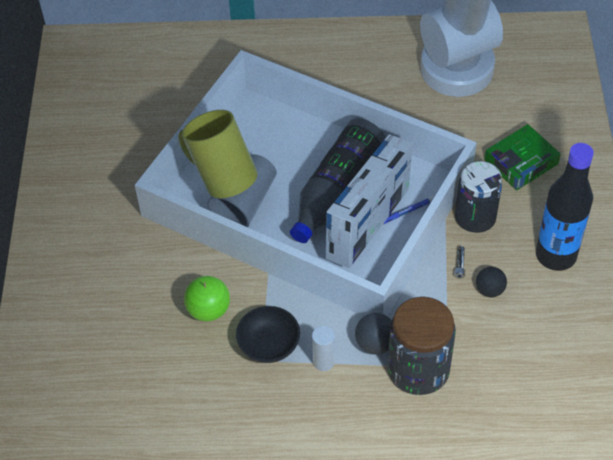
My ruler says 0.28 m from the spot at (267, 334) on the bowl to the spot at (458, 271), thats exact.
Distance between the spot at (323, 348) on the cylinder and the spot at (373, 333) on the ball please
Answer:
0.07 m
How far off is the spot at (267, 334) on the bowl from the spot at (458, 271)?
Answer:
0.28 m
